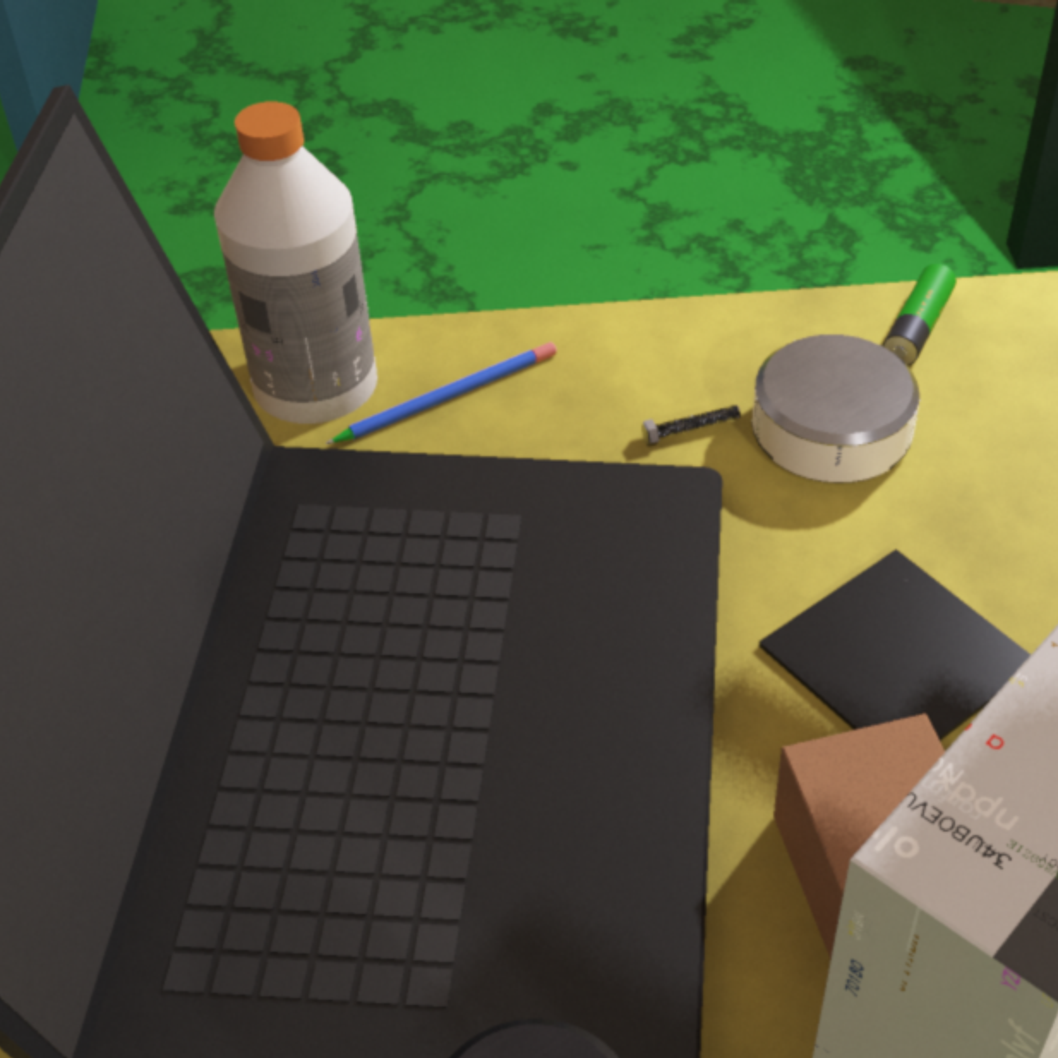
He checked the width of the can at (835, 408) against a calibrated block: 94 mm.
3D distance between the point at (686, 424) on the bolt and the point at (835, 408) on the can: 92 mm
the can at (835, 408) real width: 94 mm
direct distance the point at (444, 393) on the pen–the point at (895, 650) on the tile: 323 mm
